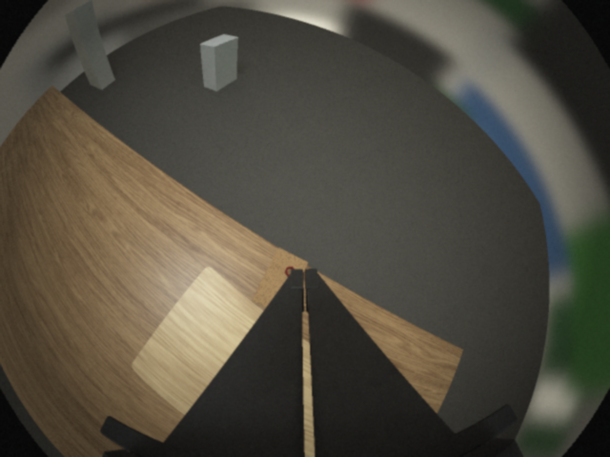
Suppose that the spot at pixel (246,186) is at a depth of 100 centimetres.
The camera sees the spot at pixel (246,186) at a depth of 100 centimetres.
